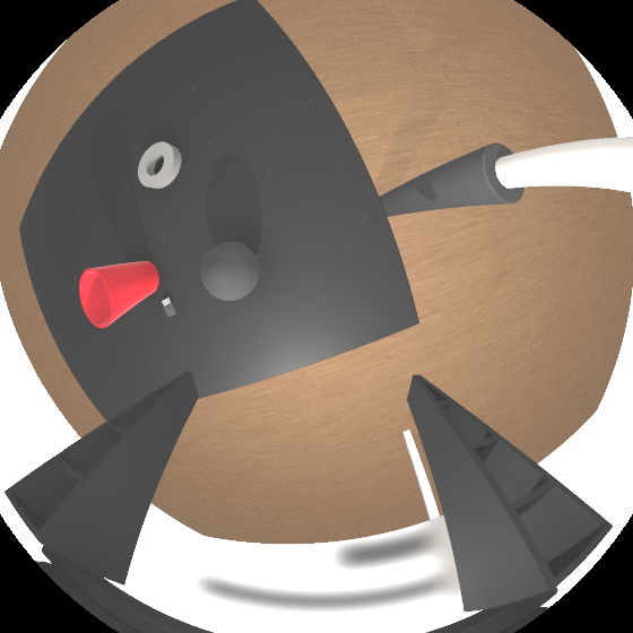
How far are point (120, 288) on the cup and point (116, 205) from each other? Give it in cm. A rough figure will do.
17
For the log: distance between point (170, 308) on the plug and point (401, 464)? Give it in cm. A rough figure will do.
217
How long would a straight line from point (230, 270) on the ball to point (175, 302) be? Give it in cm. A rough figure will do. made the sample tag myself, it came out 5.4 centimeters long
15
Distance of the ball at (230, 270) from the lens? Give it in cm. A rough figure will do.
21
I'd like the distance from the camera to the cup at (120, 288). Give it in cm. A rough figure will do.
20
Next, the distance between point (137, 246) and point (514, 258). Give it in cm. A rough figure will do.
170
